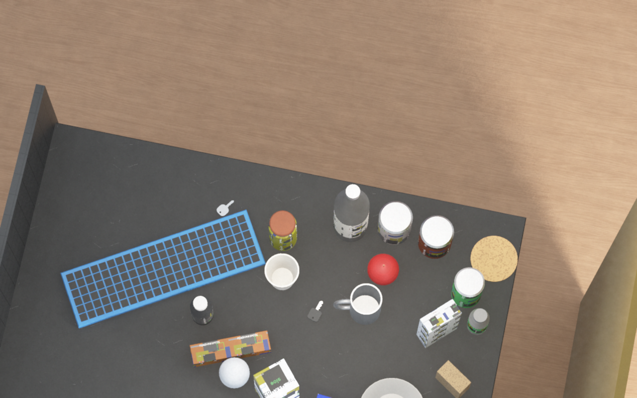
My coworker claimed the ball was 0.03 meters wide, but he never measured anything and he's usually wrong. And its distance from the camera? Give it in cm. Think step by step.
Physical size ≈ 6.6 cm
Endpoints: (219, 372), (249, 372)
Apparent size = 249 - 219 = 30 px
Focal length ≈ 2350 px
Depth = focal length · physical size / apparent size = 2350 · 6.6 / 30 = 517.0 cm
